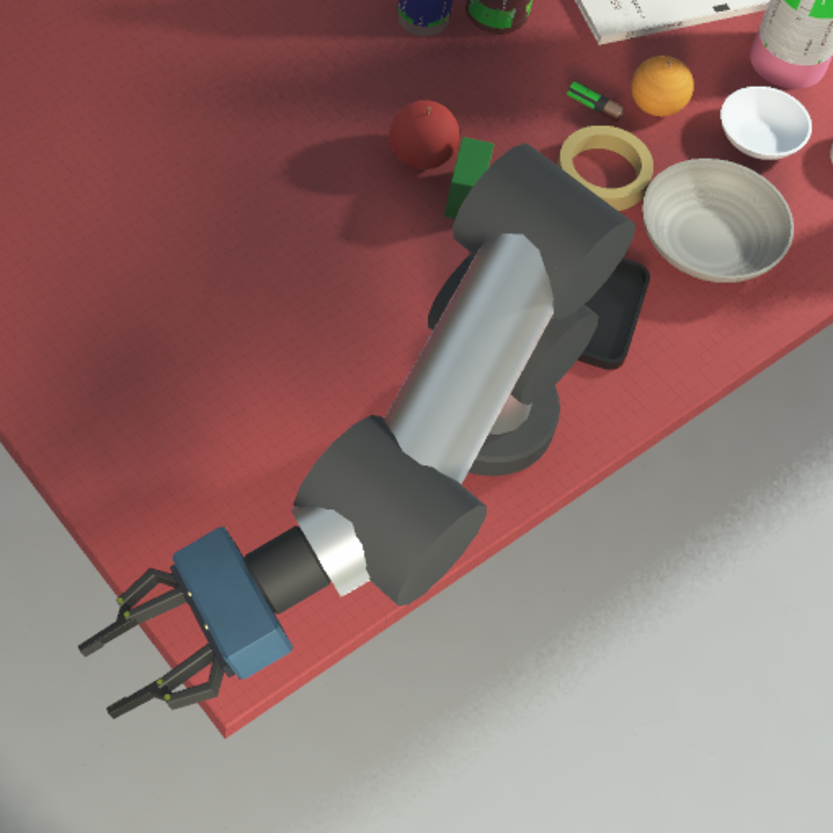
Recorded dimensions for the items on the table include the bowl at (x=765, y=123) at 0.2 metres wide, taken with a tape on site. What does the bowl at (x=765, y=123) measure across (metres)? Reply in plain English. 0.2 metres, going by the figure you gave.
